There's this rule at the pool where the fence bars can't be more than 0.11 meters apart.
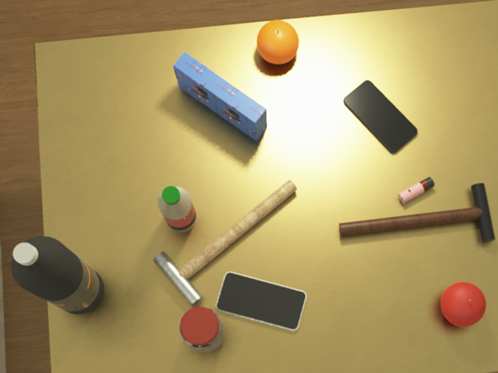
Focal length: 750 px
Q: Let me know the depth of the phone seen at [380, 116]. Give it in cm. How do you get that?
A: Actual size: about 7.1 cm
Edge pixels: (367, 128), (393, 103)
Size in the image = sqrt((393 - 367)^2 + (128 - 103)^2) = 36 px
Distance from the camera = focal length * actual size / size in the image = 750 * 7.1 / 36 = 147.9 cm
